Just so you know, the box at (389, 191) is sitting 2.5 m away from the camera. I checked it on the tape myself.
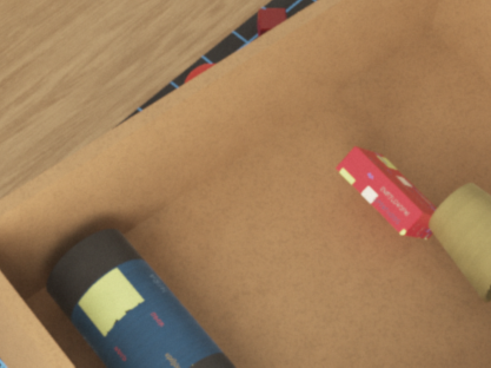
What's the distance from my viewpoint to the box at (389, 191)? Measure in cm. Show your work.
Distance ≈ 250.0 cm, as given
There's nothing to calculate: the depth is 250.0 cm.
